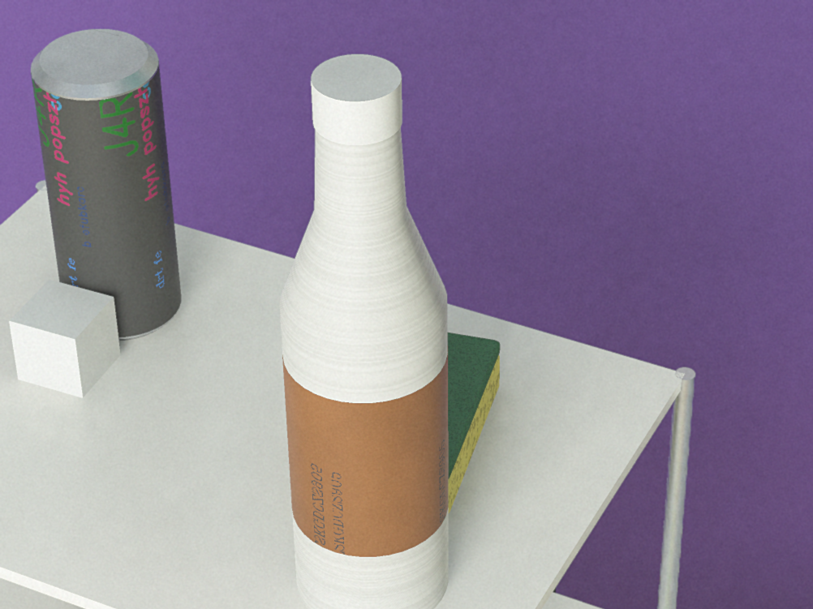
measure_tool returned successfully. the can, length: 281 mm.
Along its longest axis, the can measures 281 mm.
